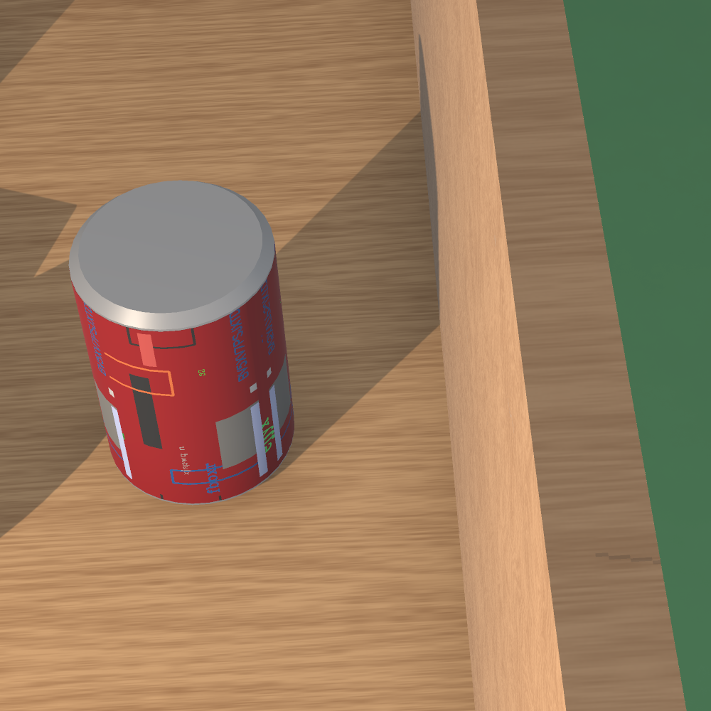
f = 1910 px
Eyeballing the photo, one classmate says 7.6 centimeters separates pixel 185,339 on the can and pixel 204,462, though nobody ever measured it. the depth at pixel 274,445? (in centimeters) 73.6
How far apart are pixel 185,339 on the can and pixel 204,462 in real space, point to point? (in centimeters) 7
